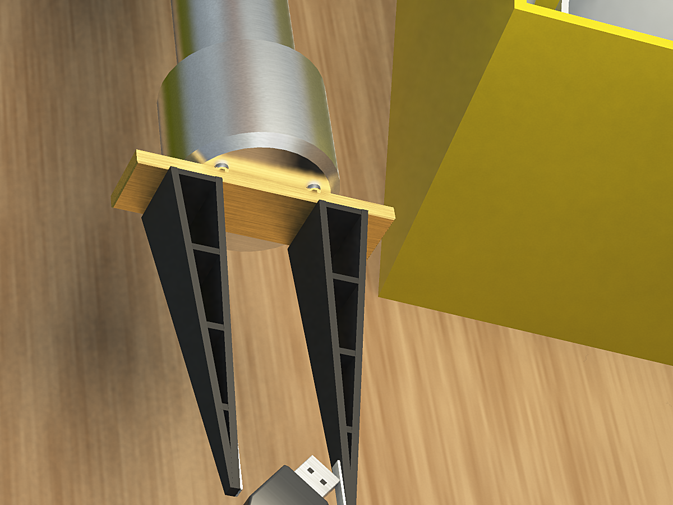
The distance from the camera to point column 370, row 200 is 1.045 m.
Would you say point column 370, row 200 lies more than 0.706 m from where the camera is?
yep
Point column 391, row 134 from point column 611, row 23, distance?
approximately 0.116 m
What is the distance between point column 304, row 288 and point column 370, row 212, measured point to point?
approximately 0.039 m
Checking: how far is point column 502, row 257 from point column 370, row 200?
approximately 0.088 m
